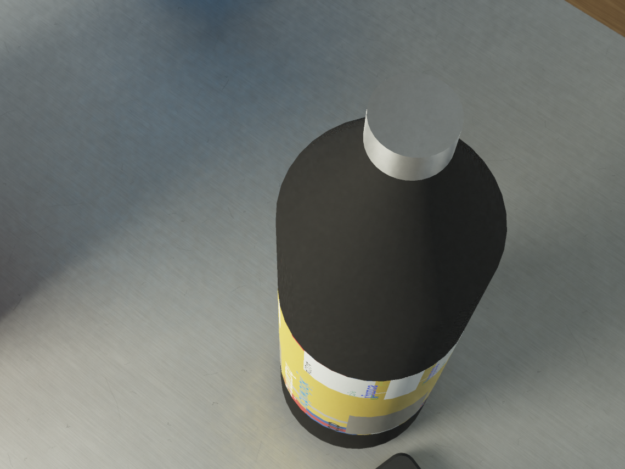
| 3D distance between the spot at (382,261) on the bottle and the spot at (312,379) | 5.6 in |
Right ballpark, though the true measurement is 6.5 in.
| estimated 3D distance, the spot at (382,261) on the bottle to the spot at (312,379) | 6.5 in |
